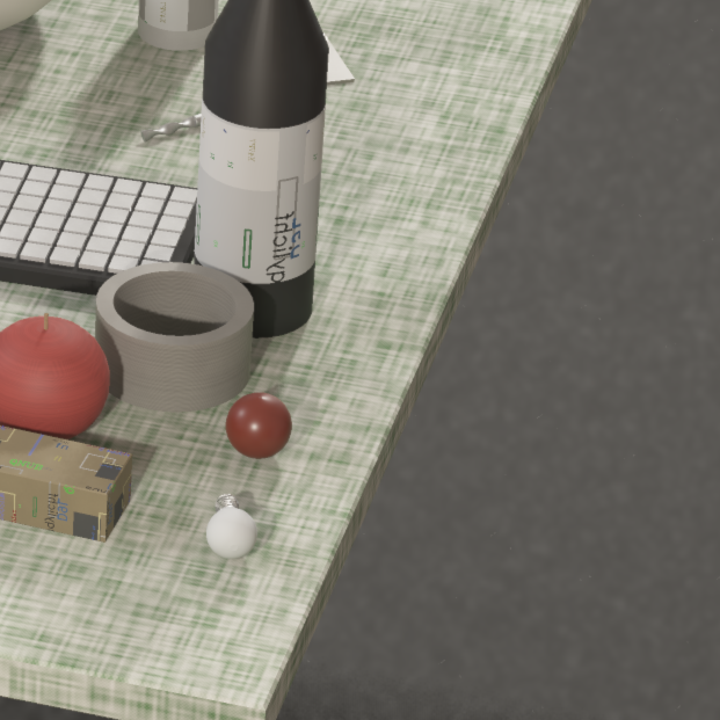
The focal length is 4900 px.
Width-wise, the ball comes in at 0.04 metres.
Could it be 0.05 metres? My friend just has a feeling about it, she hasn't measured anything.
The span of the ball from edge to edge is 0.04 metres.
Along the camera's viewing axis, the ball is 2.91 metres out.
